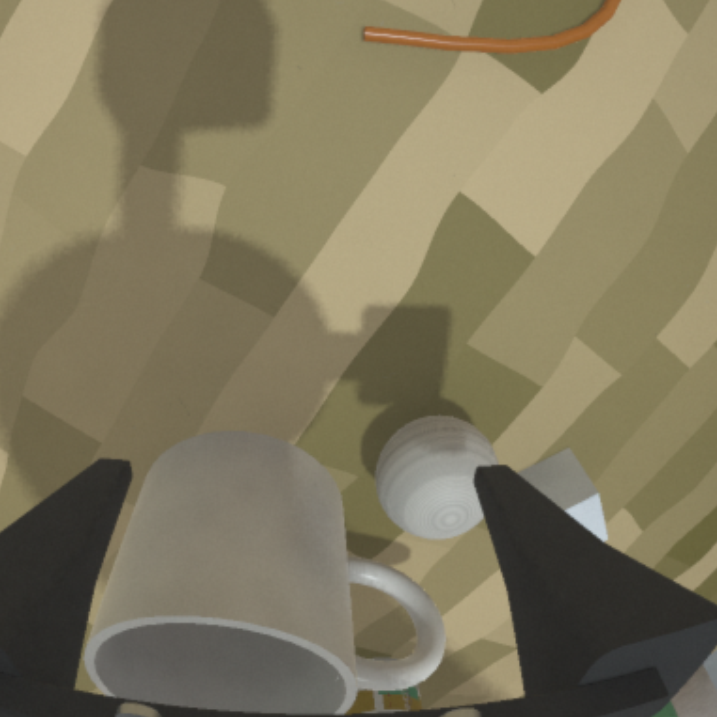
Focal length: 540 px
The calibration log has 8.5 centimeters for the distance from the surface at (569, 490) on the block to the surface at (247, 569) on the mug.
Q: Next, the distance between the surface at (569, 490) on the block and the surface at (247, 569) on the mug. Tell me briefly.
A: Straight line: 8.5 centimeters.
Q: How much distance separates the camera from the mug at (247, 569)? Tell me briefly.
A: 9.5 centimeters.
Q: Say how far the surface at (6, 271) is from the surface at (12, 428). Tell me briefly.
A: 4.7 centimeters
